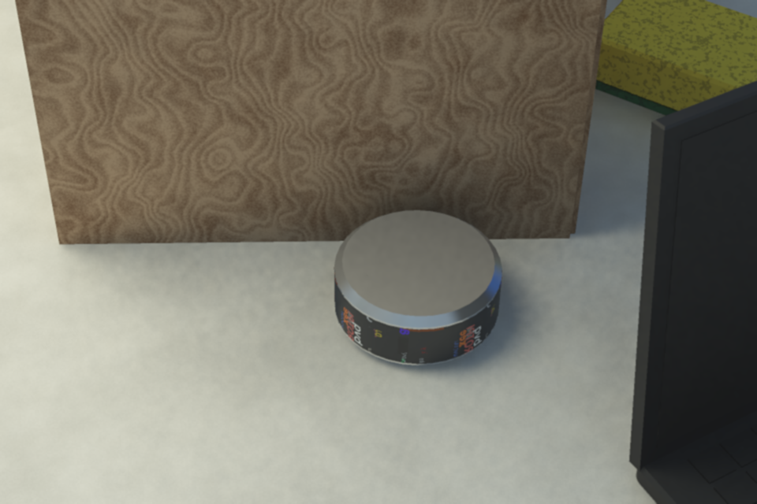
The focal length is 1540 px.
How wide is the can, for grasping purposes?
83 mm
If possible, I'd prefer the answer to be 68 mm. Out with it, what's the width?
83 mm
